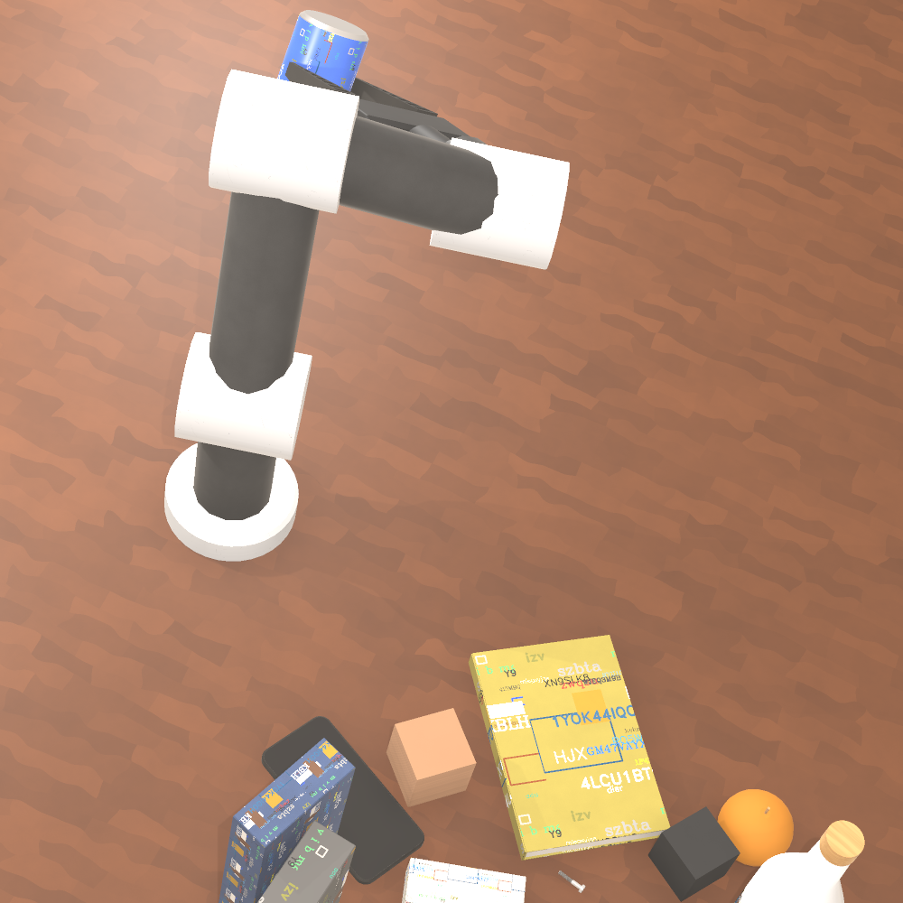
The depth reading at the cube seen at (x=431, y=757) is 171 cm.
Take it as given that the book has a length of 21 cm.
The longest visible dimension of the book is 21 cm.
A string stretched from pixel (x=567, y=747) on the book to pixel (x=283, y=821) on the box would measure 37 cm.
